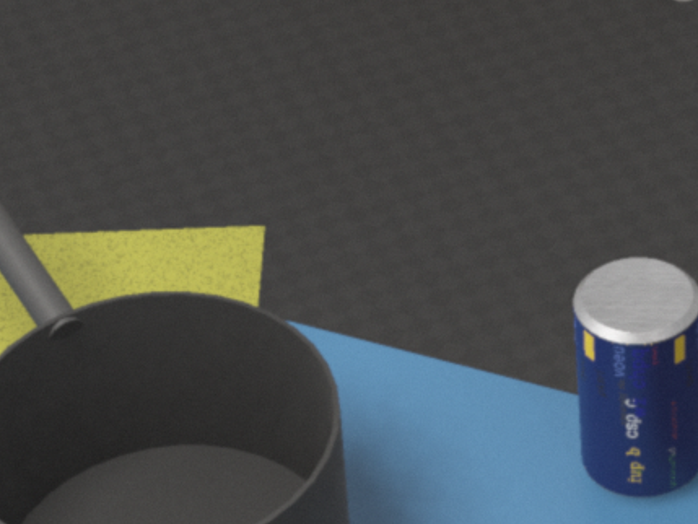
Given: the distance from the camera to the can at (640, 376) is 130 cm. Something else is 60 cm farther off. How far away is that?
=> 190 cm
